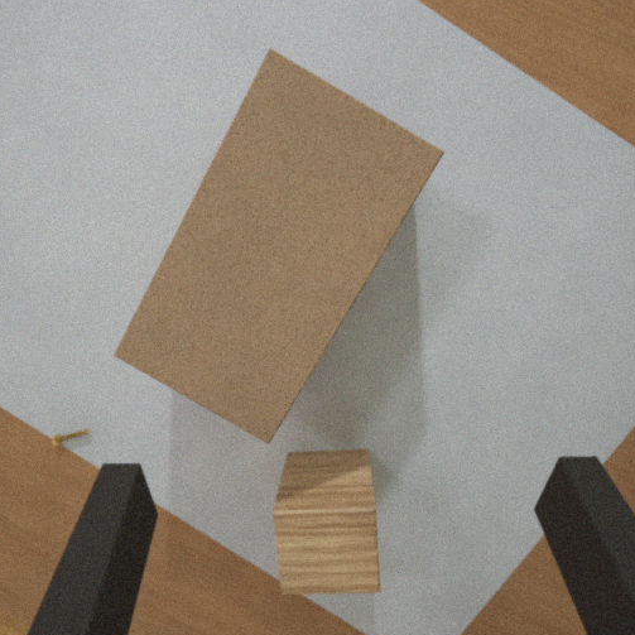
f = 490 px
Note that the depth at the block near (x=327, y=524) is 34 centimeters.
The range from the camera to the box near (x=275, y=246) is 29.8 centimeters.
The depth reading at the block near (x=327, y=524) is 34 centimeters.
